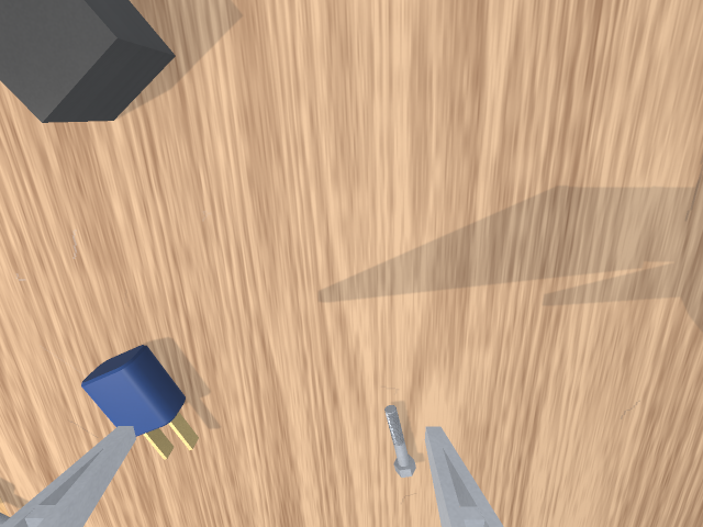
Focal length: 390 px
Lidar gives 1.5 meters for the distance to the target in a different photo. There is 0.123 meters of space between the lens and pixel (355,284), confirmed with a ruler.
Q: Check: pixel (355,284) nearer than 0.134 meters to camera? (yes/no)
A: yes
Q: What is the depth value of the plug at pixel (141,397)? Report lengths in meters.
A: 0.124 meters
